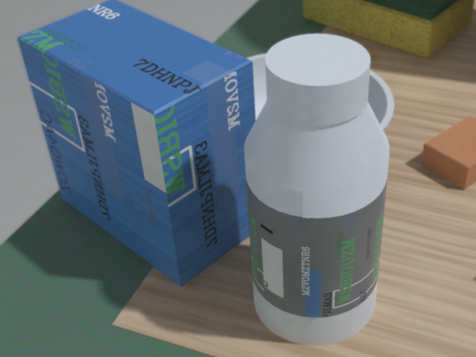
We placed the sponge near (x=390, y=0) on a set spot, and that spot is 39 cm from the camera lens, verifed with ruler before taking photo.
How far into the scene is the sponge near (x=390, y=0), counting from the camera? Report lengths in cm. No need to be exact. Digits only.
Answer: 39
